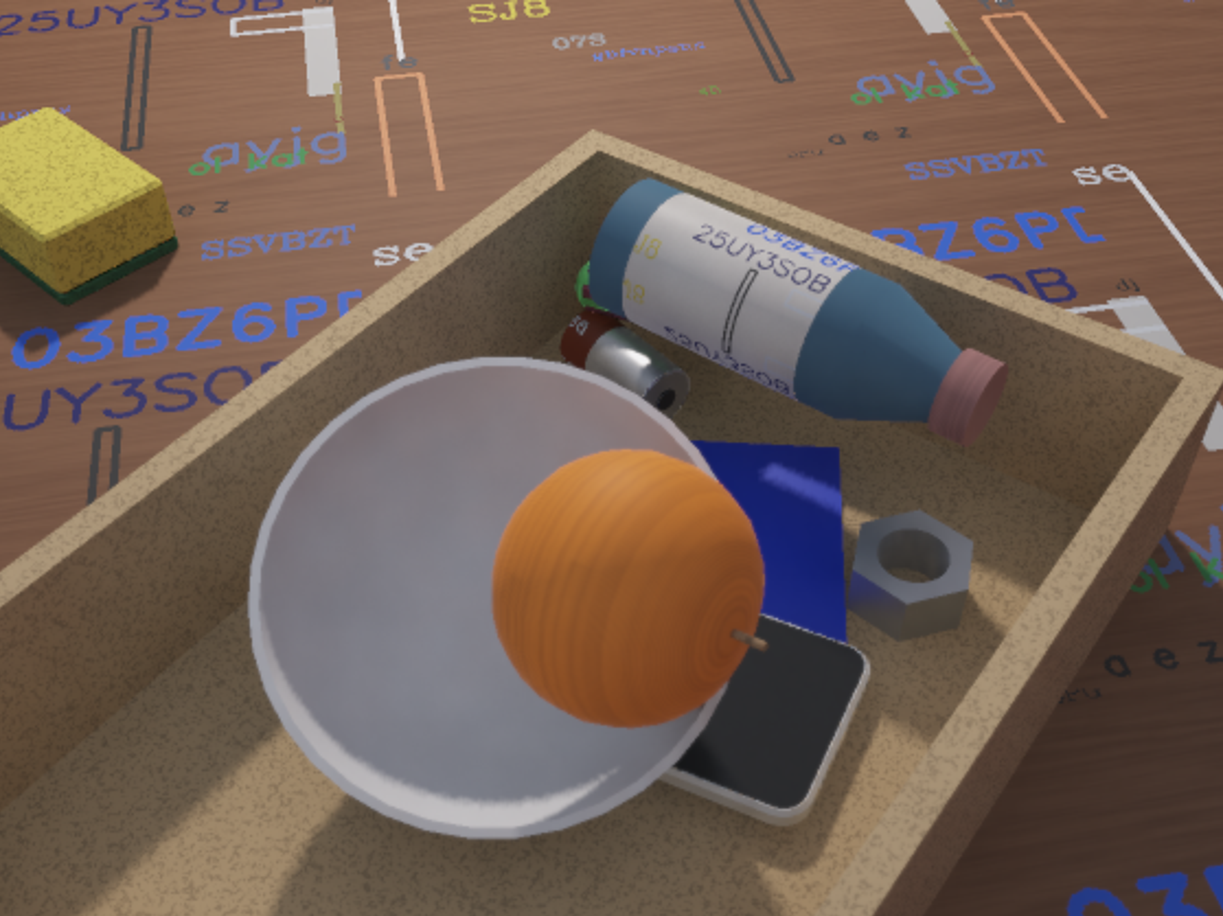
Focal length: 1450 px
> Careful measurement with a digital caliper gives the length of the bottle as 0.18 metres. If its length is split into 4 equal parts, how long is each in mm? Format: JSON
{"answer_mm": 45}
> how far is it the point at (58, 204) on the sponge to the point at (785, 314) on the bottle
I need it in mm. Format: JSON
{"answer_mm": 404}
